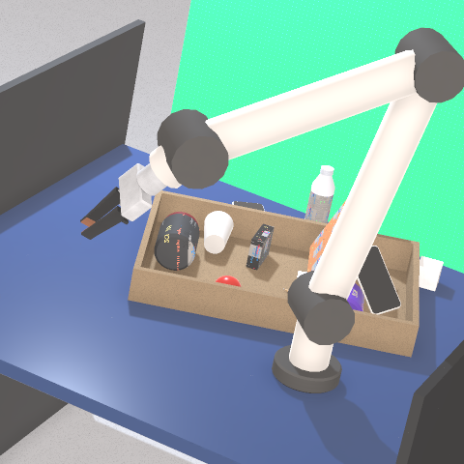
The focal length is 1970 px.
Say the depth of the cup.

Estimated at 14.2 feet.

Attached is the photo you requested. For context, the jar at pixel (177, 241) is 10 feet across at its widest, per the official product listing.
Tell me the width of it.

That 10 feet doesn't fit this picture. I'd estimate 0.3 feet.

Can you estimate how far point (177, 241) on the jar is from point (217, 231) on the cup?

Somewhere around 0.5 feet.

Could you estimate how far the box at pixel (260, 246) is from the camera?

The depth is 14.1 feet.

